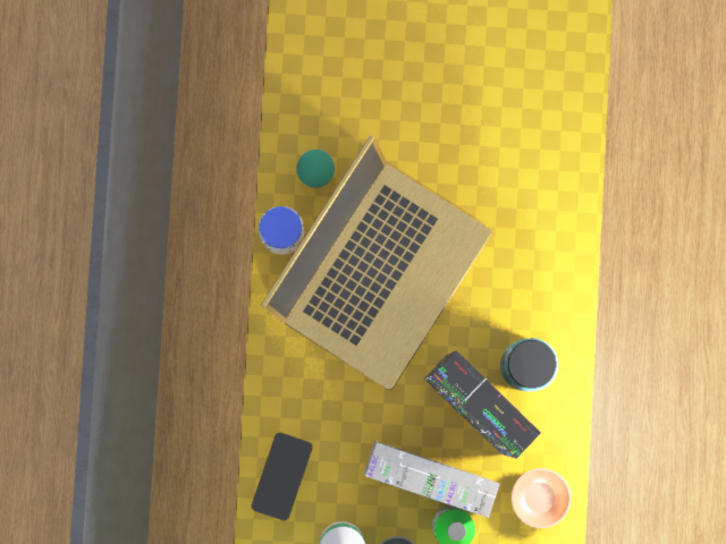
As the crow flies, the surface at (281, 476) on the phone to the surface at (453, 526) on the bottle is 0.33m.
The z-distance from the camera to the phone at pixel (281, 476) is 3.36m.
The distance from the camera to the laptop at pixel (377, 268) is 3.39m.
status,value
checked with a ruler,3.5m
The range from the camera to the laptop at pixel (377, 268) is 3.5m.
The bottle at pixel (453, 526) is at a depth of 3.32m.
